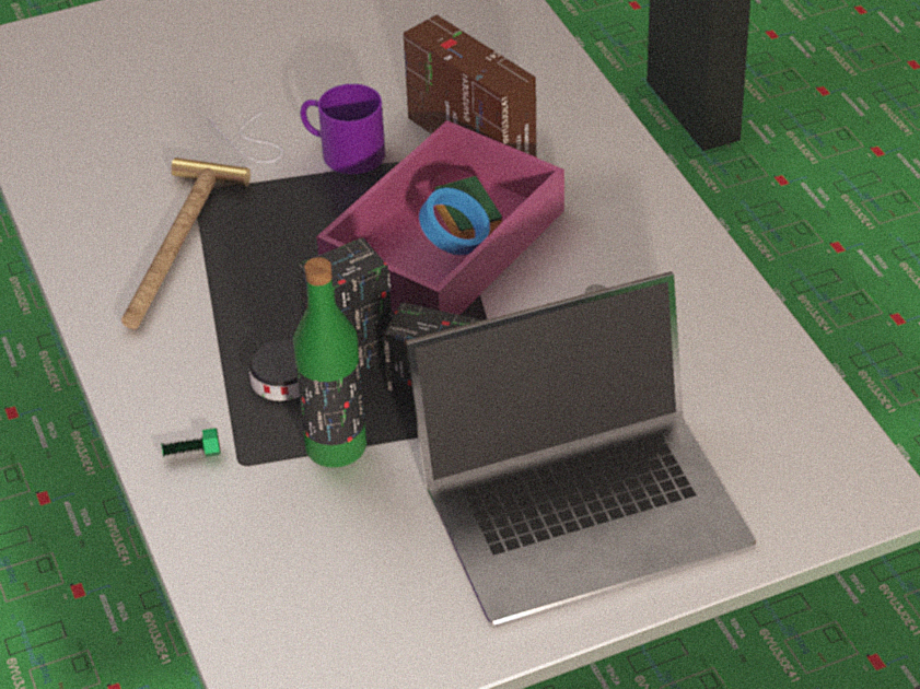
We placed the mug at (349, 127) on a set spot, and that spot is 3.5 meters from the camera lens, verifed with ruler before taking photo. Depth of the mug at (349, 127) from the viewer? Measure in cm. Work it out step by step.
Distance from the camera ≈ 350.0 cm, as given
No estimate is needed, so the answer is 350.0 cm.
